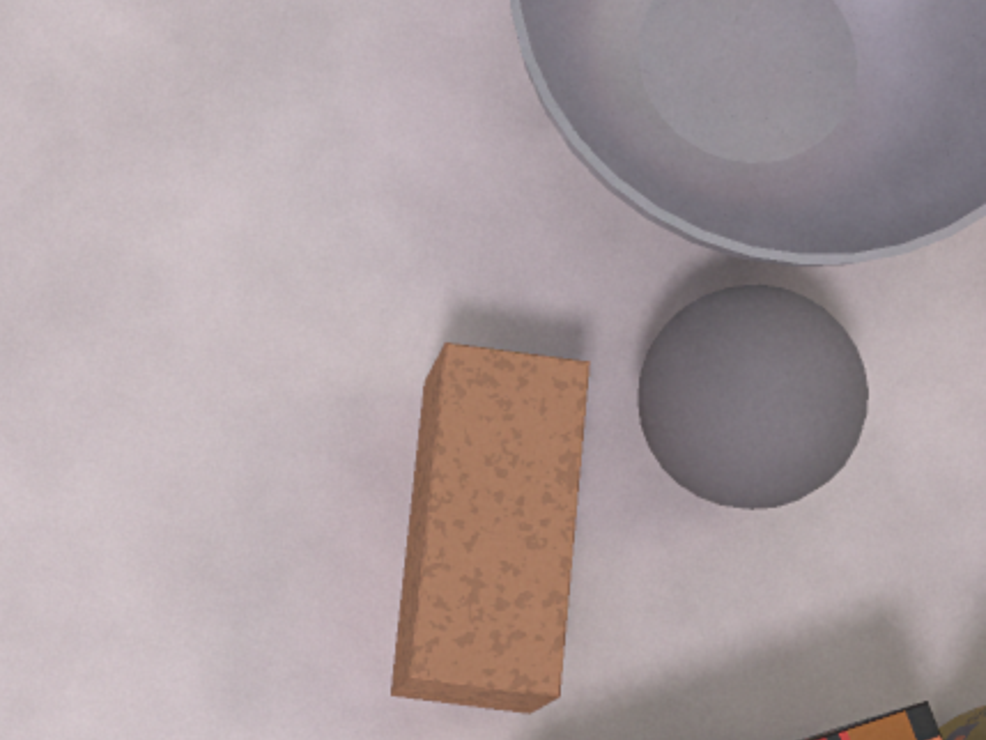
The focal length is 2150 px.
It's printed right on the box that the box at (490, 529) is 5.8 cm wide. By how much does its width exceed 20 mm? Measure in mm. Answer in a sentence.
That comes to 38 mm.

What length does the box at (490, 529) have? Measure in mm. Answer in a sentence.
It's 125 mm long.

